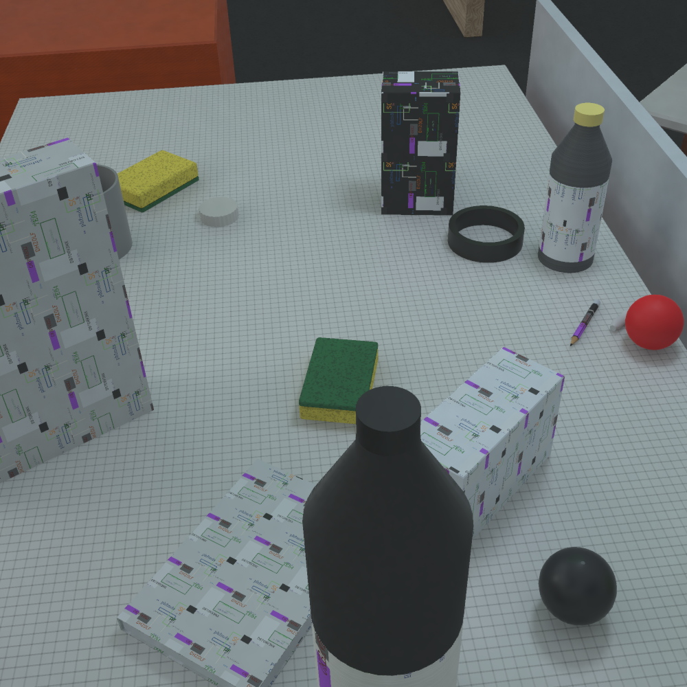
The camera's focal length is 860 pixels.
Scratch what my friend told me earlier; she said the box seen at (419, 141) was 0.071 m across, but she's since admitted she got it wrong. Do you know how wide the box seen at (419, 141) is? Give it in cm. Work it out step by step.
Distance ≈ 104.5 cm
Opposite edges: (381, 143), (457, 143)
Apparent span = 457 − 381 = 76 px
Actual span = distance × apparent span ÷ focal length = 104.5 × 76 ÷ 860 = 9.2 cm
